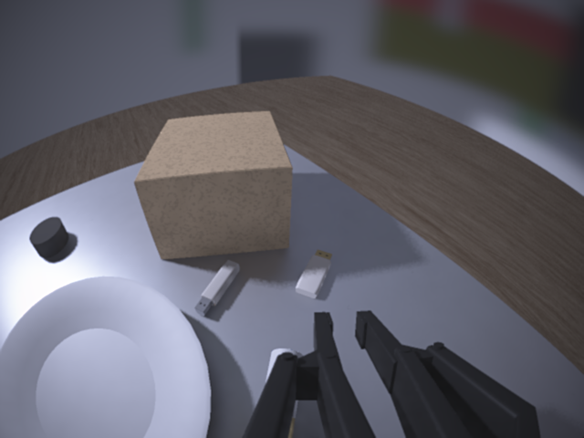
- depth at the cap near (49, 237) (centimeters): 22
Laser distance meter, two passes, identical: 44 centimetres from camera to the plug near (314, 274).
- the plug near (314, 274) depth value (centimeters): 44
